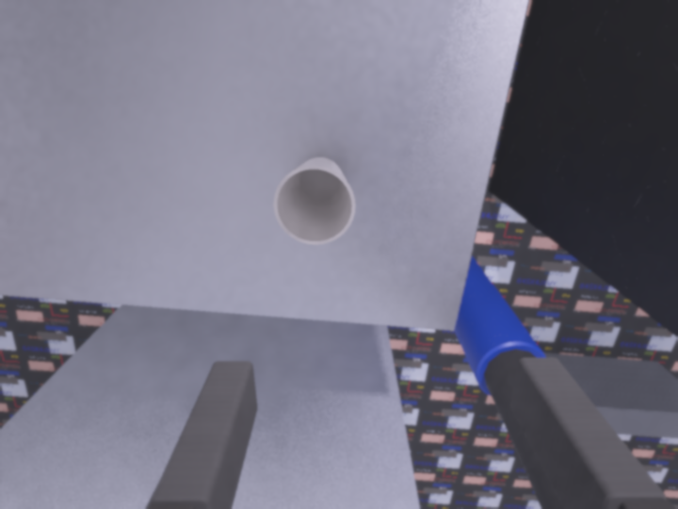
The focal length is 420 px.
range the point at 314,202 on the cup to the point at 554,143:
0.75 m
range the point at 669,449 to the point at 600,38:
1.793 m
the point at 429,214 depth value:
0.473 m
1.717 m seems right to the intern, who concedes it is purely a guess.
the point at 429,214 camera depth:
0.473 m
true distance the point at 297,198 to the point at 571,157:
0.717 m
